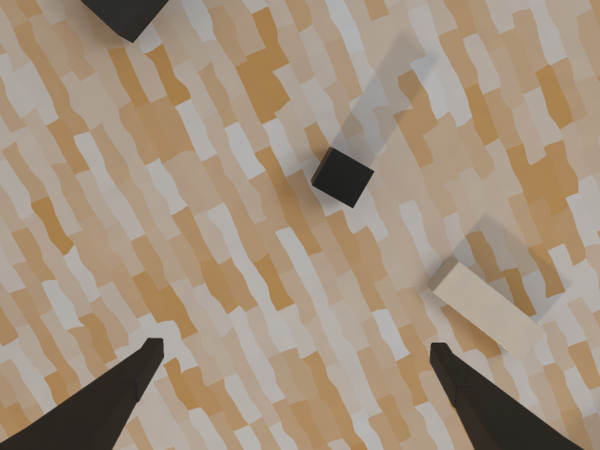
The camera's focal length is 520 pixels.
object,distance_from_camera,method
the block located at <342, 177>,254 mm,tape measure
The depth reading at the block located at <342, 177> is 254 mm.
